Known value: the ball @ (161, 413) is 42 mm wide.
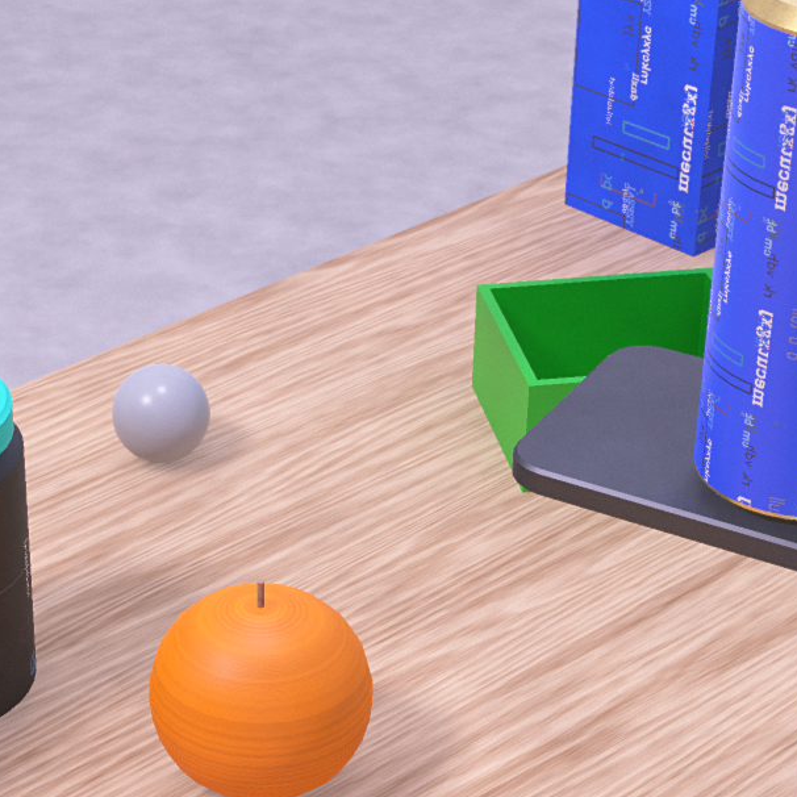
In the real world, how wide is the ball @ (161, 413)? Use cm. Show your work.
Actual size ≈ 4.2 cm (given)
No estimate is needed, so the answer is 4.2 cm.
